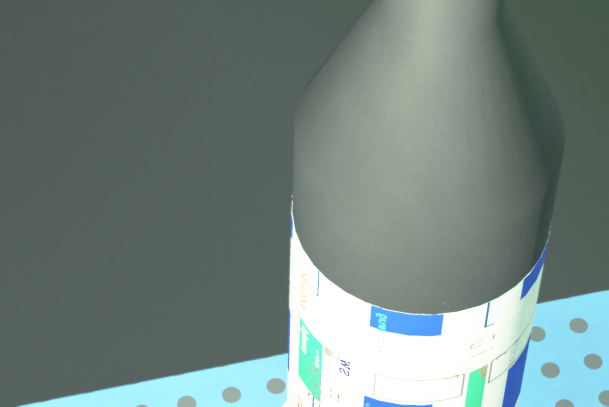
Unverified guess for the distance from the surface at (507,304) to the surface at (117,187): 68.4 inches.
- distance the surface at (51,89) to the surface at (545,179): 62 inches.
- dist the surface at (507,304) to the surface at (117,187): 57.2 inches.
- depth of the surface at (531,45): 85.3 inches.
